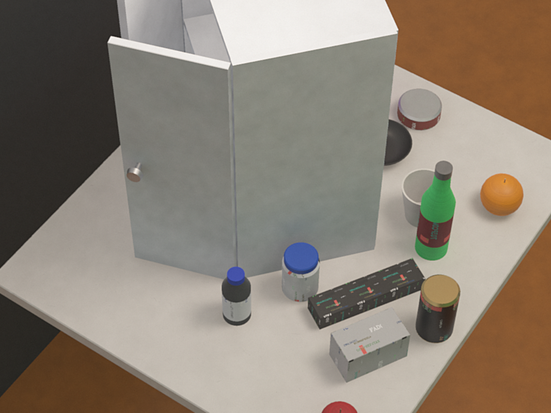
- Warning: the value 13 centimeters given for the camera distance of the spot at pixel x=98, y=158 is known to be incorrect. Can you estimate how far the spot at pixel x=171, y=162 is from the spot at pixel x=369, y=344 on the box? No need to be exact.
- 45 centimeters
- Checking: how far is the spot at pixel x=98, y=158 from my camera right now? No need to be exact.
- 307 centimeters
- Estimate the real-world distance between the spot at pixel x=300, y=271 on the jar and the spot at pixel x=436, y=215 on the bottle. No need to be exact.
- 26 centimeters
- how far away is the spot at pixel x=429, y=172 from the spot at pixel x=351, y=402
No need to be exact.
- 46 centimeters
